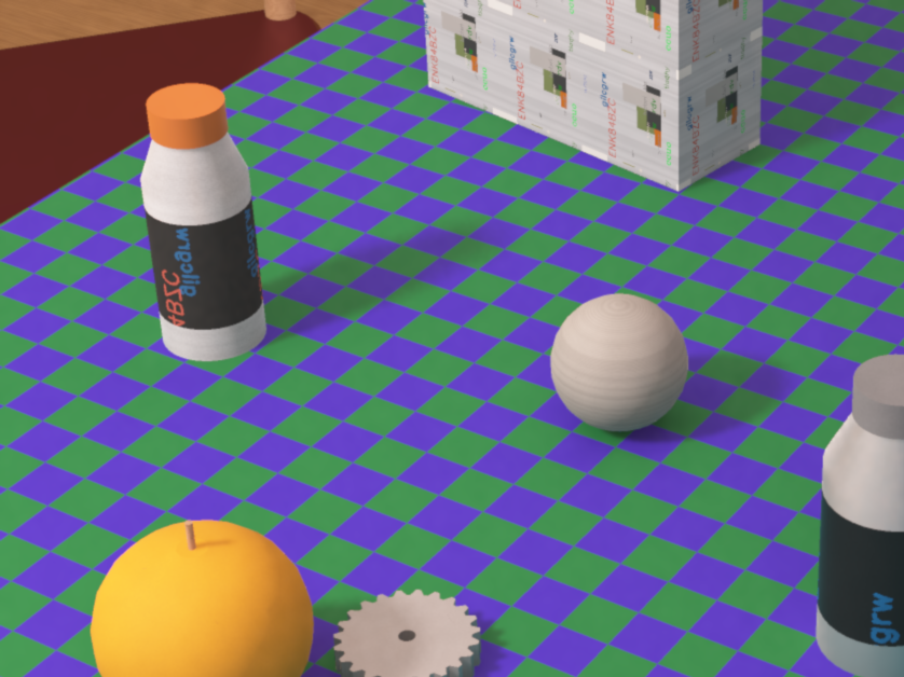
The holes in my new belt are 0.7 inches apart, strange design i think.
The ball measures 2 inches across.
